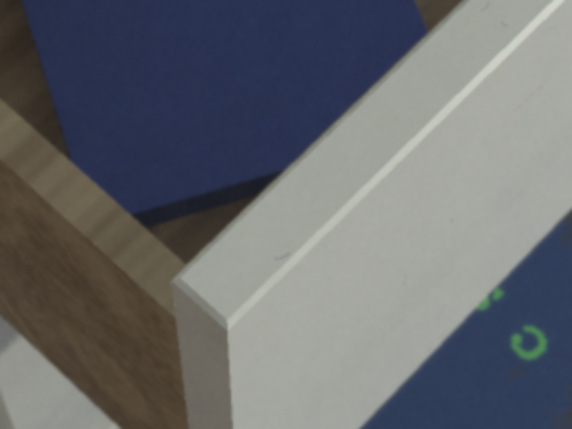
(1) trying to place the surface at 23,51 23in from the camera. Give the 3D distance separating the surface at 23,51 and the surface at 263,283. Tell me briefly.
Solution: 7.3in or so.
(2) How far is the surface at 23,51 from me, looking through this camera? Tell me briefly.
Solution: Estimated at 18.6in.
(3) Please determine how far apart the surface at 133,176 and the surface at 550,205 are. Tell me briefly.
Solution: Roughly 3.7in.
